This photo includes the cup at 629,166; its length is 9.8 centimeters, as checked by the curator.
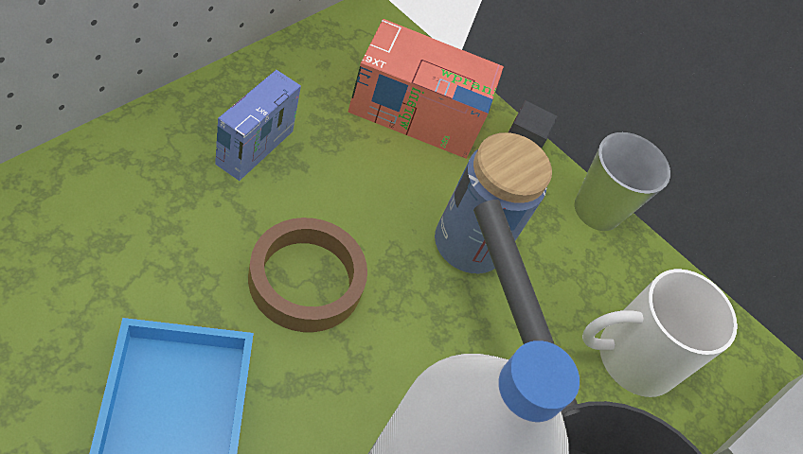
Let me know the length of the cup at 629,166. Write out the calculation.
Actual size ≈ 9.8 cm (as stated)
Answer: 9.8 cm
